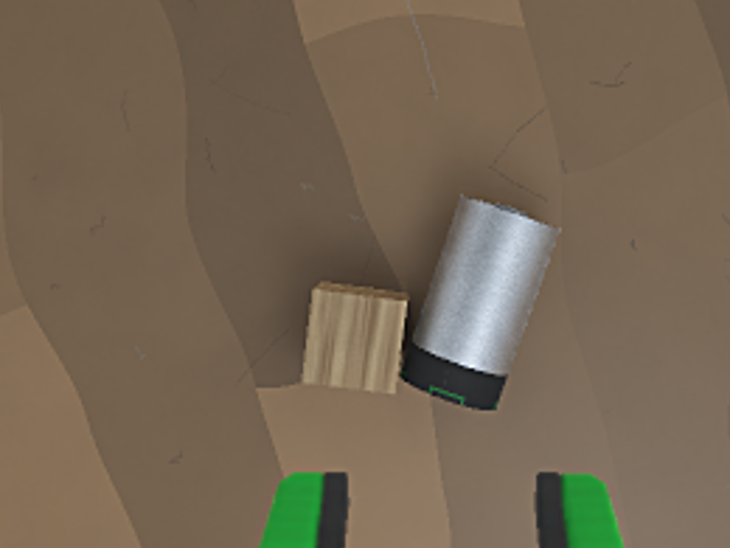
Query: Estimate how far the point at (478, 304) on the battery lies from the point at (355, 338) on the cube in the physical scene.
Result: 1.6 inches.
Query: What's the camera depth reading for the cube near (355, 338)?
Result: 13.1 inches.
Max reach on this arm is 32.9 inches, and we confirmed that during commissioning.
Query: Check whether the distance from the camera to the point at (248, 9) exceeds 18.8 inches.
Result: No.
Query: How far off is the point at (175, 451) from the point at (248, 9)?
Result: 5.8 inches.
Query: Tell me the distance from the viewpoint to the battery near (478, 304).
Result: 12.8 inches.
